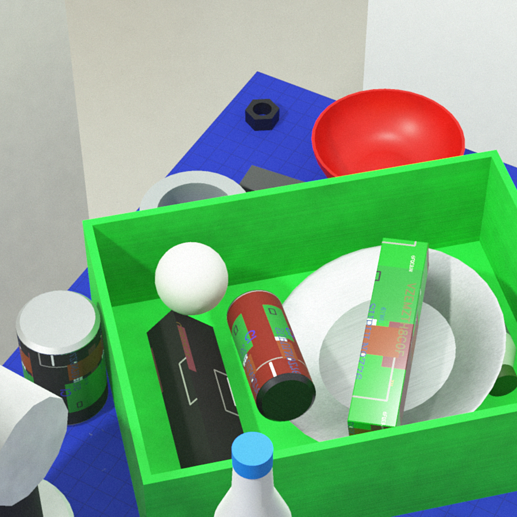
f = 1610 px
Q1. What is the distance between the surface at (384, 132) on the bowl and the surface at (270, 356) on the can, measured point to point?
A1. 0.41 metres

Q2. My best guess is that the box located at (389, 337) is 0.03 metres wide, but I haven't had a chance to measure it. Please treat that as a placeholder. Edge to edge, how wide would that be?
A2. 0.04 metres

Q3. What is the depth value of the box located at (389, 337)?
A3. 1.41 metres

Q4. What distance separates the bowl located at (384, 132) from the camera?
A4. 1.71 metres

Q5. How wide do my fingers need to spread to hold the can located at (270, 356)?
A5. 0.05 metres

